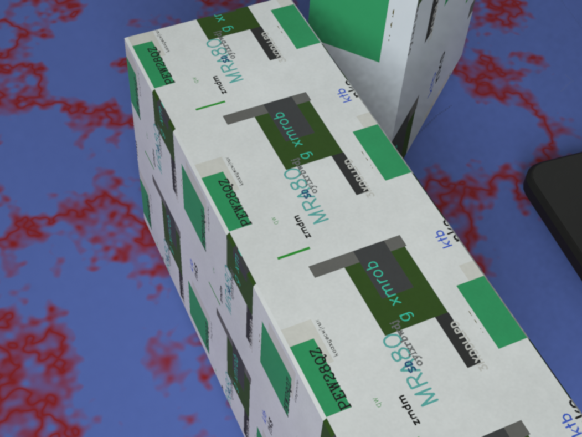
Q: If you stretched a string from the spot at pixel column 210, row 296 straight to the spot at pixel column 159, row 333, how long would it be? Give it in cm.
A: 4.7 centimeters
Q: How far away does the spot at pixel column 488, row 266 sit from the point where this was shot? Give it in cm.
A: 34.7 centimeters
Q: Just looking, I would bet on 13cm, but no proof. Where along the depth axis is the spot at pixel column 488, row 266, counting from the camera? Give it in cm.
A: 34.7 centimeters
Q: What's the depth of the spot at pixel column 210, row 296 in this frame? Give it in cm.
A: 28.3 centimeters
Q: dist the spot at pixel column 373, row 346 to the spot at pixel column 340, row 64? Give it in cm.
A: 12.9 centimeters
